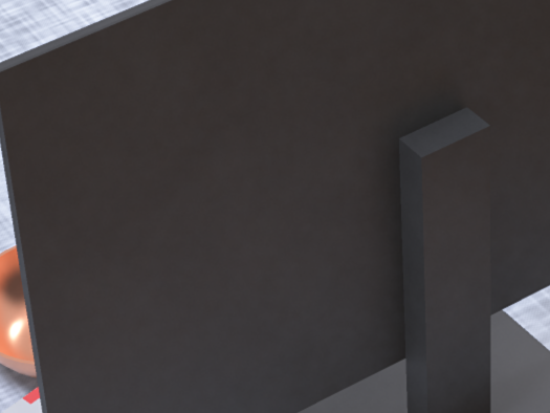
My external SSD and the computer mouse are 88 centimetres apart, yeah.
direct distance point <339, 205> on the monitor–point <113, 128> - 21 centimetres.
